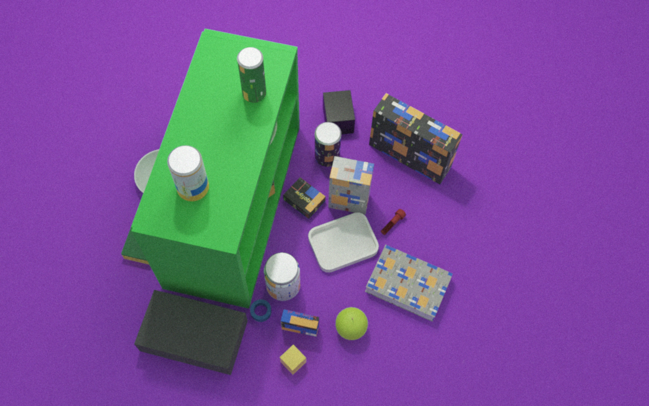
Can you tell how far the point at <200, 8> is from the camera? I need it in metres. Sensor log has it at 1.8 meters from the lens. 1.8 meters.
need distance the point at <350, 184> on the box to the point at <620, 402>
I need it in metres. 0.64 meters.
